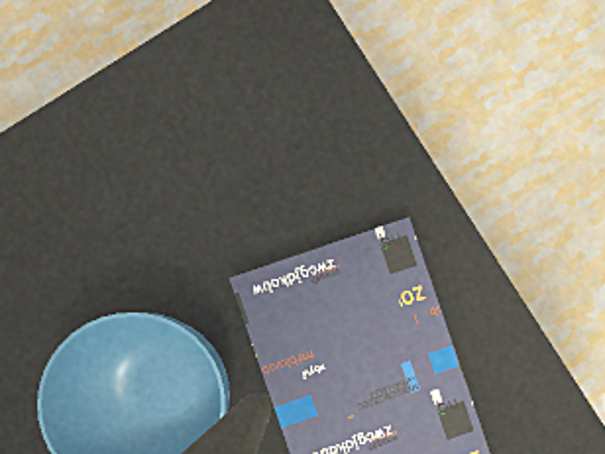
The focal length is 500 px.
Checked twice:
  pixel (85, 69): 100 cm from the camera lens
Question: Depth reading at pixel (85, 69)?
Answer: 100 cm

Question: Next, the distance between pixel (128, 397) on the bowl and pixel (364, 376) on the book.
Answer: 15.6 cm

